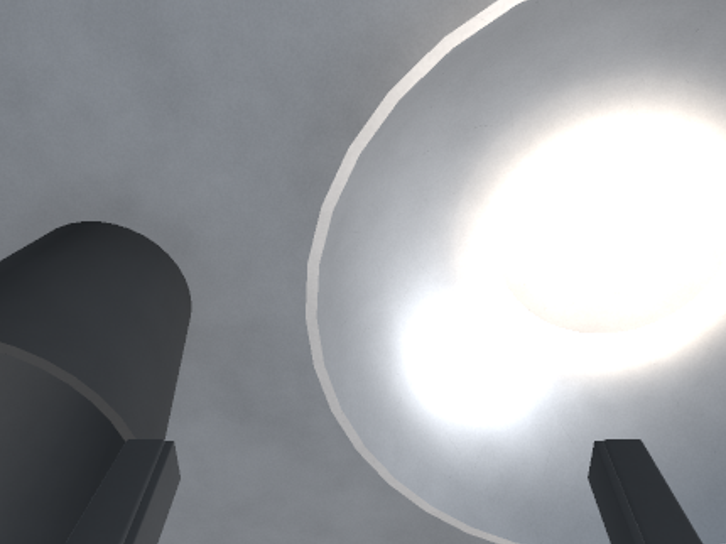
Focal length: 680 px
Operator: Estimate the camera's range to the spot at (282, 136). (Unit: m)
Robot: ~0.215 m
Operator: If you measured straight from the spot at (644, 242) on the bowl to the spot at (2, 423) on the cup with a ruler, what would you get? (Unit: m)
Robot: ~0.217 m
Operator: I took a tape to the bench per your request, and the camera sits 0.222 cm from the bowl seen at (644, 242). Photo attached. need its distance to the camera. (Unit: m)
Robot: Roughly 0.222 m. The 0.222 cm figure must have the wrong number or unit.
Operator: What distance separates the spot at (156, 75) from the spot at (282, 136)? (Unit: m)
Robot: ~0.042 m
